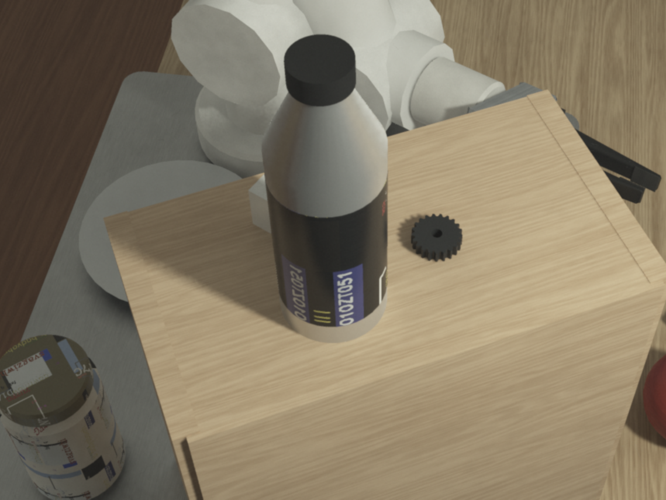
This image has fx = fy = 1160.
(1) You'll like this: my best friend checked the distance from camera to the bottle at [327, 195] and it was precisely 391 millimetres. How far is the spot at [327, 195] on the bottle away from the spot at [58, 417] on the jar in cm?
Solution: 26.7 centimeters
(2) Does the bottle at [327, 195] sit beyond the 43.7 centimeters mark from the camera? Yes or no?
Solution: no
